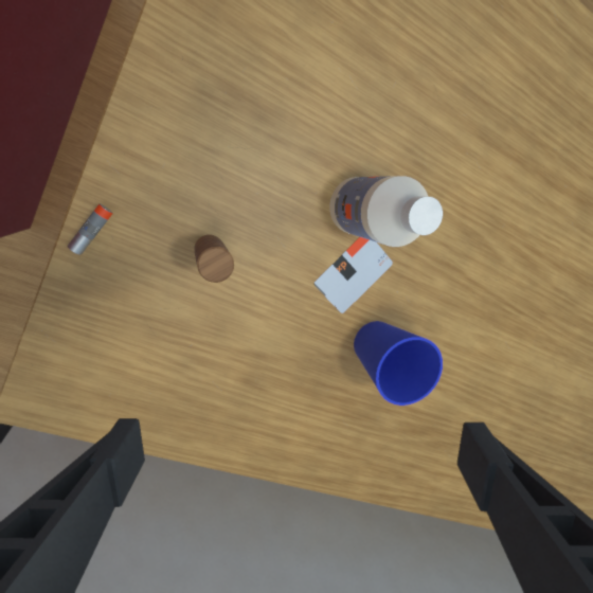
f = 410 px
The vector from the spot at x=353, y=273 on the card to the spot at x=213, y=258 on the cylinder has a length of 18.8 cm.
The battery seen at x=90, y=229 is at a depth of 37.3 cm.
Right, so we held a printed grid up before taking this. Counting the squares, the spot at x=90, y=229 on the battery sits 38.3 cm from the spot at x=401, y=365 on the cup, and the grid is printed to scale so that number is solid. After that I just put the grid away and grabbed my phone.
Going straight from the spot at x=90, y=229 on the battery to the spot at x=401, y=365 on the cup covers 38.3 cm.
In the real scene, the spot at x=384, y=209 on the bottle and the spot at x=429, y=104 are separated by 19.2 cm, point to point.
